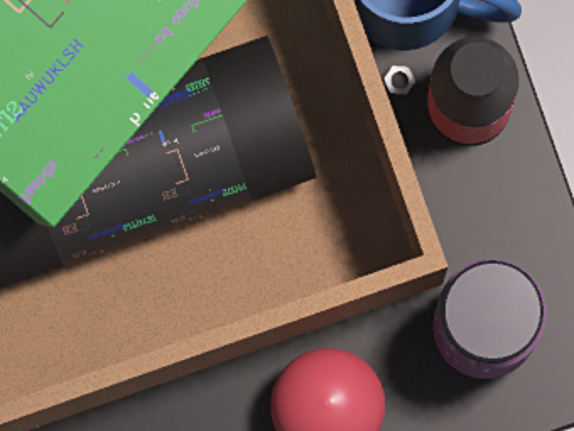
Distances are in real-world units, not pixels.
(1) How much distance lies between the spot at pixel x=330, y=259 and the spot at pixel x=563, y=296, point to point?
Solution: 0.5 feet
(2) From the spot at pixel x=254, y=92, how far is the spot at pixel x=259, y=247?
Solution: 0.4 feet
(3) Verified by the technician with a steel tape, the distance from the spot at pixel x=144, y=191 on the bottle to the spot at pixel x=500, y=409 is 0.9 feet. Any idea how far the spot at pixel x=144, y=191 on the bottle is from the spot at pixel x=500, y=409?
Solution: 0.9 feet
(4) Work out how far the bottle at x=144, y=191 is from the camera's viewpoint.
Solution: 8.4 feet
